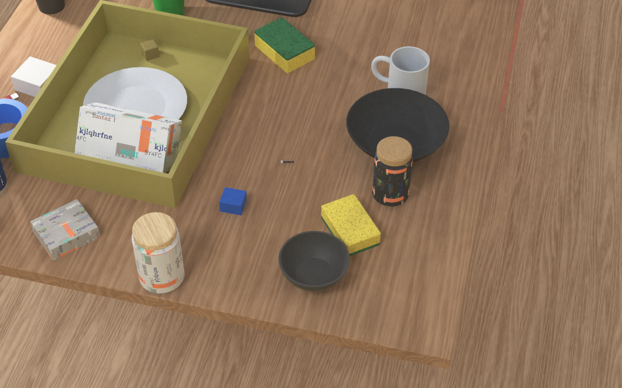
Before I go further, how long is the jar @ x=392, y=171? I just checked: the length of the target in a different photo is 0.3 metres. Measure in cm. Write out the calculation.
Distance: about 178.2 cm
Endpoints: (390, 206), (395, 136)
Apparent size = sqrt((395 - 390)^2 + (206 - 136)^2) = 70 px
Focal length: about 1070 px
Physical size = distance * apparent size / focal length = 178.2 * 70 / 1070 = 11.7 cm
